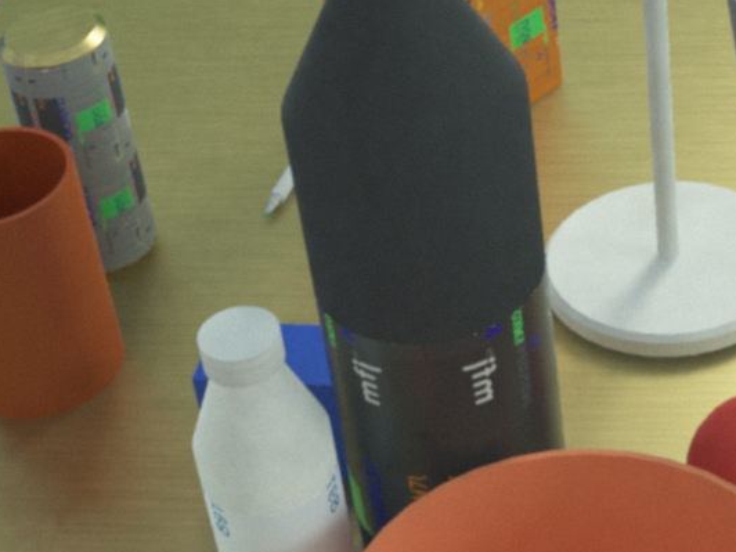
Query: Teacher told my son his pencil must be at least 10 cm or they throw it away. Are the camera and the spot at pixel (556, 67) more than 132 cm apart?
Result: Nope
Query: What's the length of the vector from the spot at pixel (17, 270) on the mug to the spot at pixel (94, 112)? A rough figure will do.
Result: 11 cm
